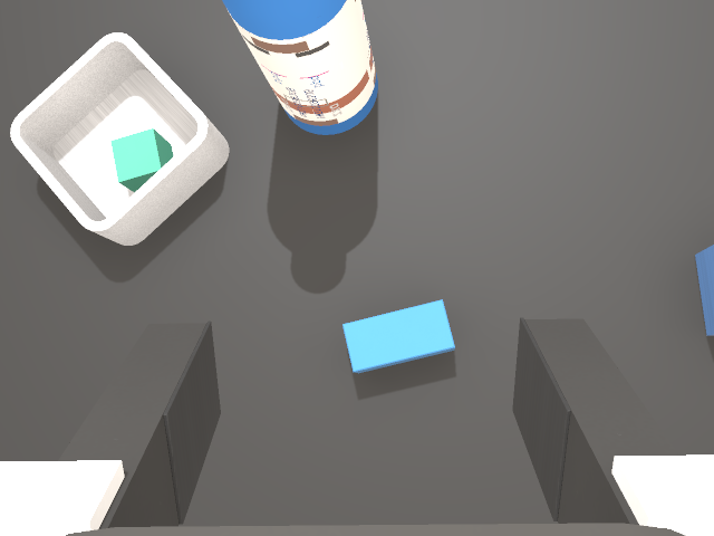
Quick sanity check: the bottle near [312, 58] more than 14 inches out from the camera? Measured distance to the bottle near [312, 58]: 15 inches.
yes
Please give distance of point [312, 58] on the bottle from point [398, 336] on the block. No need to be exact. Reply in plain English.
It comes to 7 inches.
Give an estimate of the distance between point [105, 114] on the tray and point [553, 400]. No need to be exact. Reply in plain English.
Straight line: 19 inches.
